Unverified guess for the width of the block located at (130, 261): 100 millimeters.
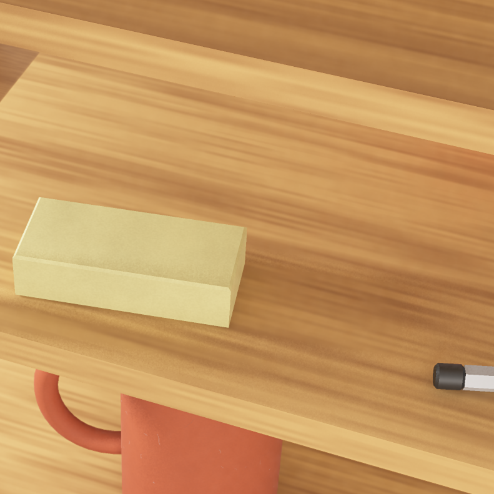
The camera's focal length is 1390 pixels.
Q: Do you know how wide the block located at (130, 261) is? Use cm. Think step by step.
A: Distance ≈ 48.5 cm
Edges: (120, 310), (136, 211)
Size in pixels = sqrt((136 - 120)^2 + (310 - 211)^2) = 100 px
True size = distance * size in pixels / focal length = 48.5 * 100 / 1390 = 3.5 cm
